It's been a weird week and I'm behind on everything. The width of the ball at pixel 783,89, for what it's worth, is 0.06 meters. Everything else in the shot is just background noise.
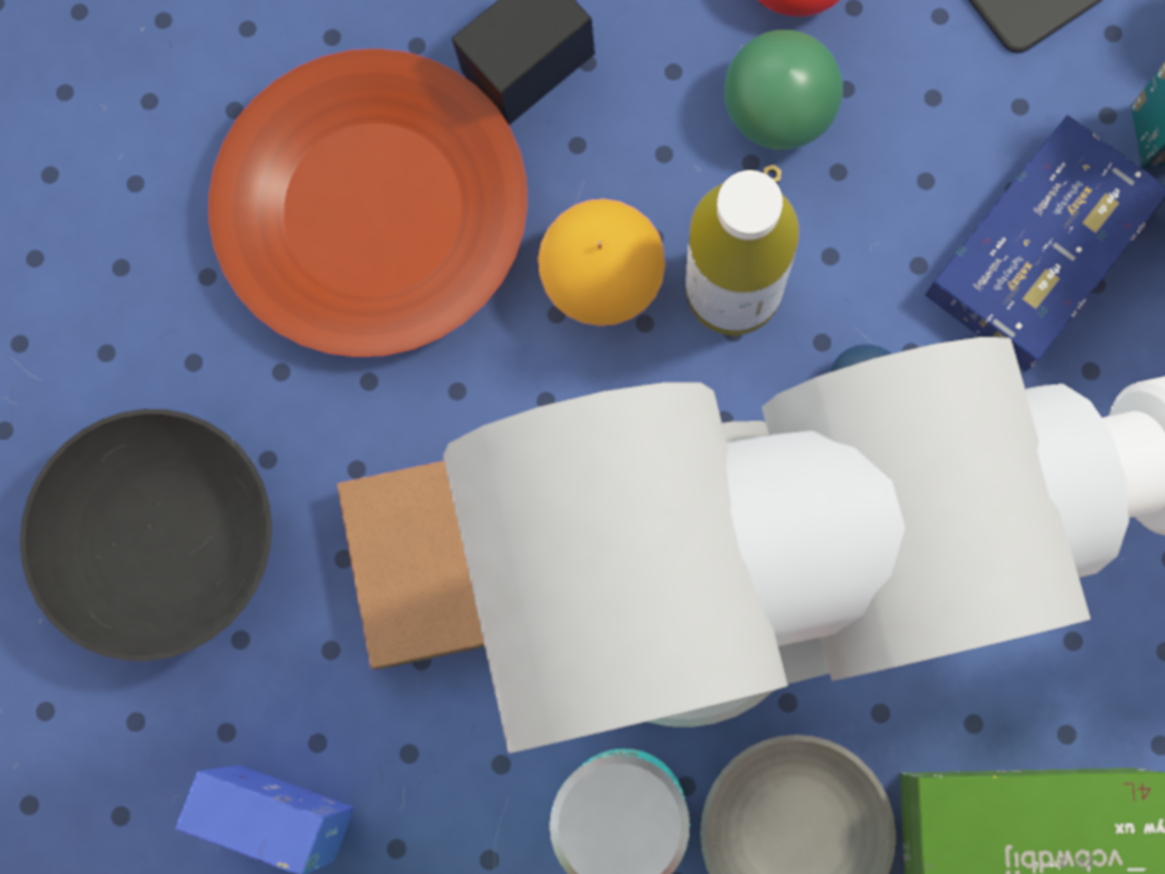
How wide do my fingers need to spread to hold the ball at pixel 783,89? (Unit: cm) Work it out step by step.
Real size ~ 6.0 cm (given)
There's nothing to calculate: the width is 6.0 cm.
